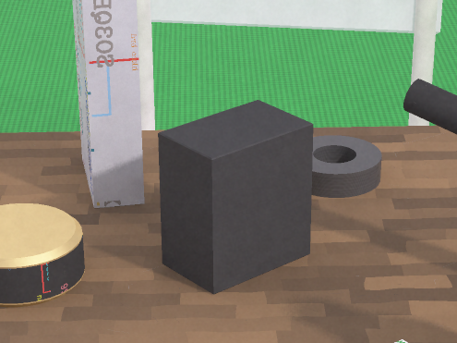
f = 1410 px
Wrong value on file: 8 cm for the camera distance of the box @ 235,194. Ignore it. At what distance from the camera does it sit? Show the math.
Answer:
Physical span: about 9.9 cm
Opposite edges: (160, 199), (311, 194)
Apparent span = sqrt((311 - 160)^2 + (199 - 194)^2) = 151 px
Depth = focal length * physical span / apparent span = 1410 * 9.9 / 151 = 92.4 cm
